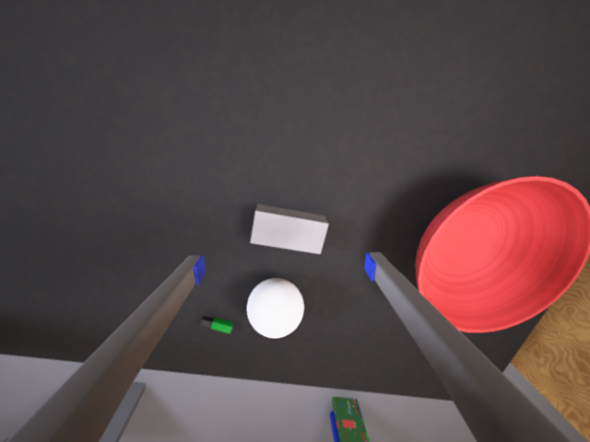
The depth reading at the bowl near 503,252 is 27.1 centimetres.
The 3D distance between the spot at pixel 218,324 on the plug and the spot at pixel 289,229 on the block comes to 14.3 centimetres.
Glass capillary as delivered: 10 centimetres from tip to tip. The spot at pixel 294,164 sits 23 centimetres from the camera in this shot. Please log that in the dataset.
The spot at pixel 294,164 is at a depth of 23 centimetres.
